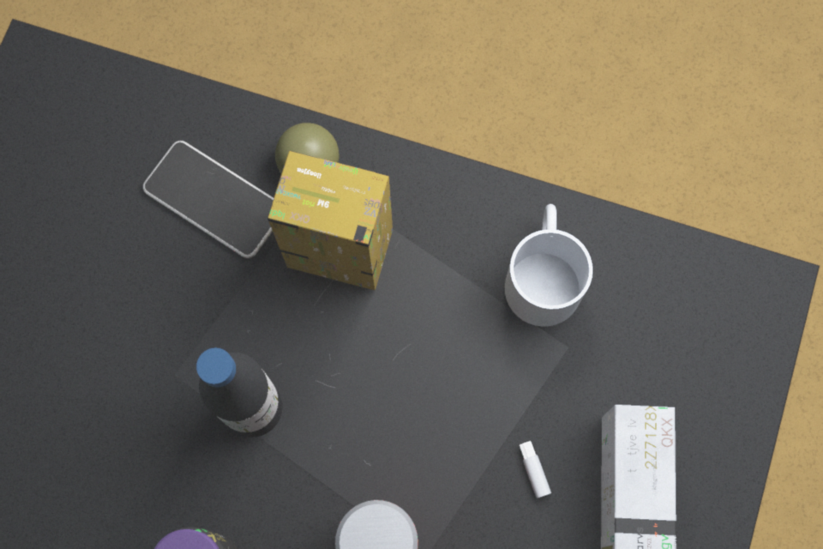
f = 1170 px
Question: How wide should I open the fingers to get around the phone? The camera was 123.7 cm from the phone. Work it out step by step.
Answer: Distance from the camera = 123.7 cm (given)
Endpoints: (195, 226), (230, 172)
Apparent span = sqrt((230 - 195)**2 + (226 - 172)**2) = 64 px
Actual span = distance from the camera * apparent span / focal length = 123.7 * 64 / 1170 = 6.8 cm
